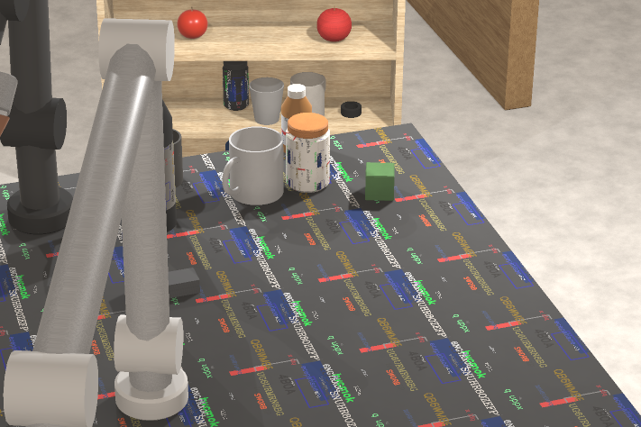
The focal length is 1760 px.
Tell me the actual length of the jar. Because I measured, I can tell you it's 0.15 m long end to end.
0.15 m
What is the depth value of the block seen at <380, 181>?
3.3 m
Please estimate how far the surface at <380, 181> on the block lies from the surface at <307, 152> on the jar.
0.15 m
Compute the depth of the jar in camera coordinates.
3.3 m
